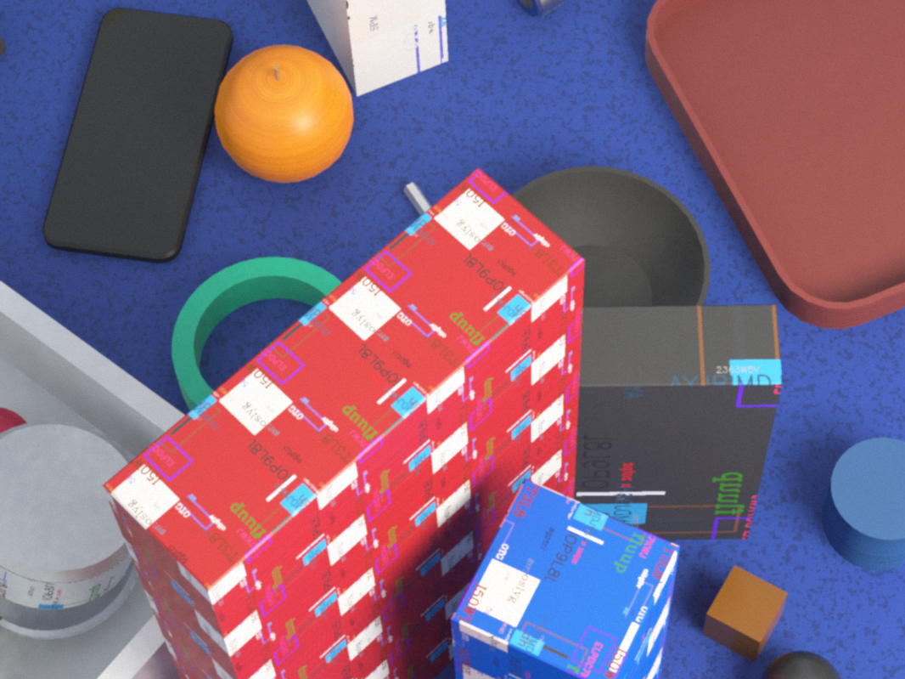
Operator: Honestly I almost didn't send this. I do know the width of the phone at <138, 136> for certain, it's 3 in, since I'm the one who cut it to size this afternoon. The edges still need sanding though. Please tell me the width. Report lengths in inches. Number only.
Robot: 3
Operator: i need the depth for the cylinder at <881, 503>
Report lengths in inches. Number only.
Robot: 45
